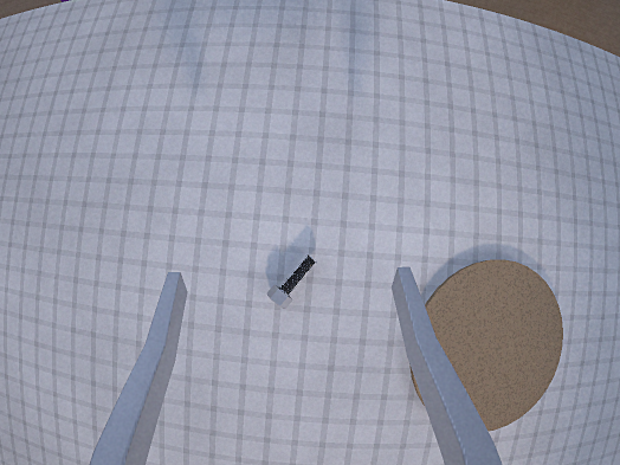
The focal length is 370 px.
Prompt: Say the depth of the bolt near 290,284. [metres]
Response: Approximately 0.16 metres.

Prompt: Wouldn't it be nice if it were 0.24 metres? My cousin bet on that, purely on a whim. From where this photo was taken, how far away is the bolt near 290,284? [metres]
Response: Maybe 0.16 metres.

